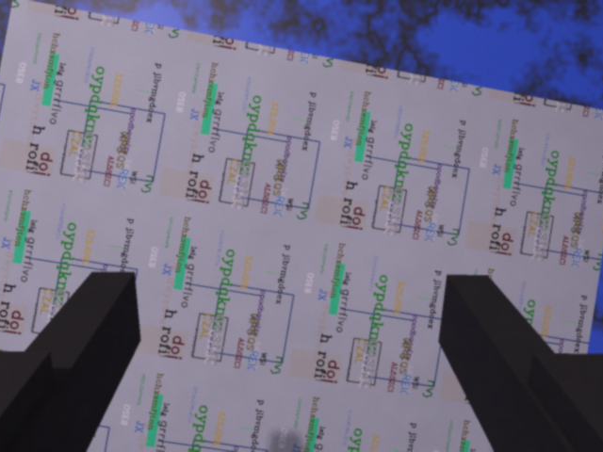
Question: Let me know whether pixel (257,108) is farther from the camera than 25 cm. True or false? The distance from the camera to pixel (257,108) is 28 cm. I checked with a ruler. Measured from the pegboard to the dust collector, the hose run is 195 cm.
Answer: True

